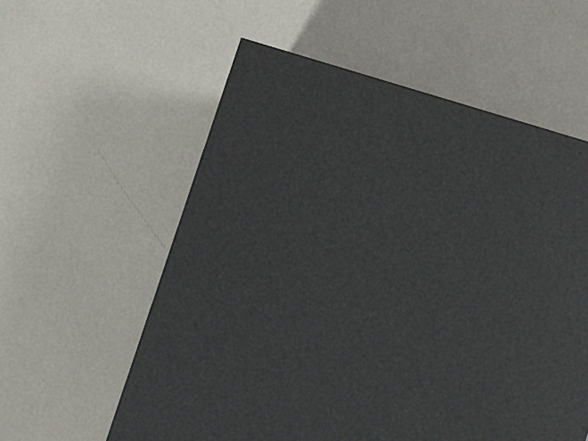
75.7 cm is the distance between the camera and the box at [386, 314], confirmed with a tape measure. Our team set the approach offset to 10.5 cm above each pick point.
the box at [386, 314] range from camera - 75.7 cm
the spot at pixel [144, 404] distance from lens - 75.5 cm
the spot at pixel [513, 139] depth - 76.7 cm
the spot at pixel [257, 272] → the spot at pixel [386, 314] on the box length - 4.6 cm
